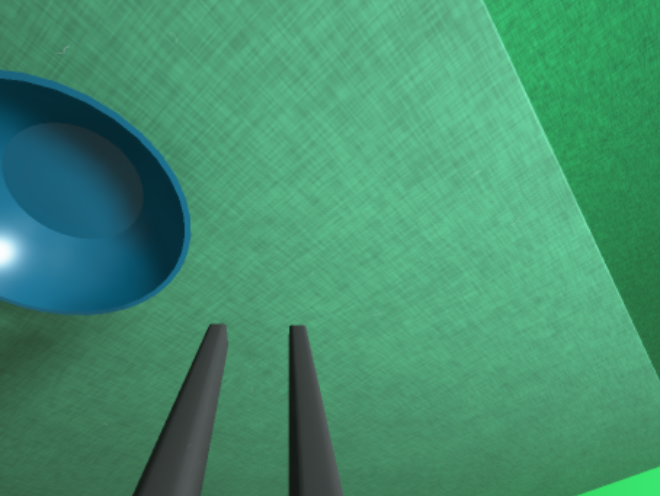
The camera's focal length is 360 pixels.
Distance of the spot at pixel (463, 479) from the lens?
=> Approx. 53.8 centimeters
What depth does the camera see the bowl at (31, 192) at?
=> Approx. 17.2 centimeters
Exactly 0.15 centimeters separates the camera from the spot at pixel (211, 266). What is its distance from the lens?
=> That 0.15 centimeters doesn't fit this picture. I'd estimate 23.1 centimeters.
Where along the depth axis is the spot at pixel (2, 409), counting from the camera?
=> Approx. 27.8 centimeters
